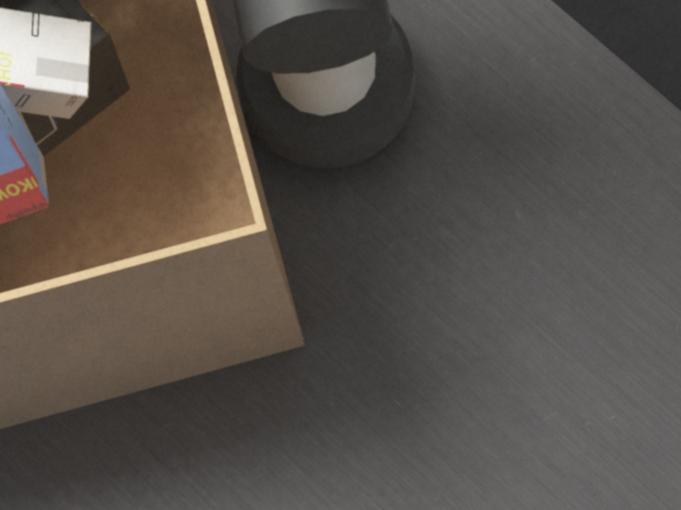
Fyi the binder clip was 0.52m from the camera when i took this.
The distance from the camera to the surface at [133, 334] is 1.21m.
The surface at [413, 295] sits 1.32m from the camera.
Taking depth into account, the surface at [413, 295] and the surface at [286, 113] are 0.13m apart.
